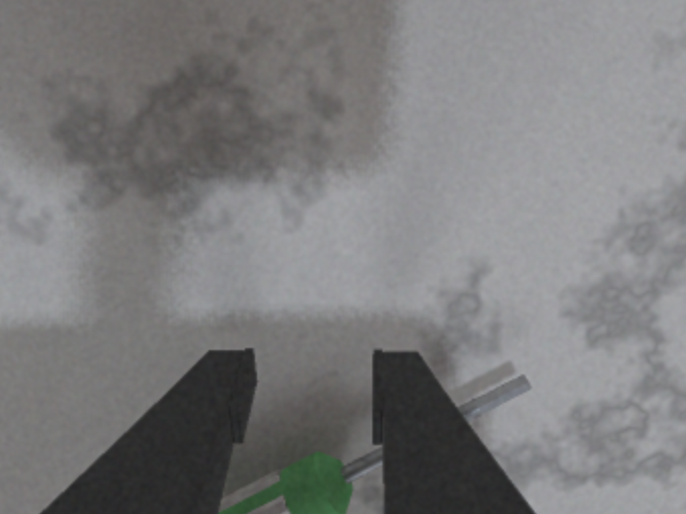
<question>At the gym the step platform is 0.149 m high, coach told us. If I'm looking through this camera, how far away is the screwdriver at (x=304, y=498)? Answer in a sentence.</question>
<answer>Seen from the camera, the screwdriver at (x=304, y=498) lies at a depth of 0.116 m.</answer>
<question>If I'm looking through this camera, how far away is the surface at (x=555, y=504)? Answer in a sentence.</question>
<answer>In camera coordinates, the surface at (x=555, y=504) has a depth of 0.135 m.</answer>
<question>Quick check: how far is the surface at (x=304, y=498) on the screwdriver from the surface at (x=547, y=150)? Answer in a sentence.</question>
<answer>From the surface at (x=304, y=498) on the screwdriver to the surface at (x=547, y=150) it is 0.073 m.</answer>
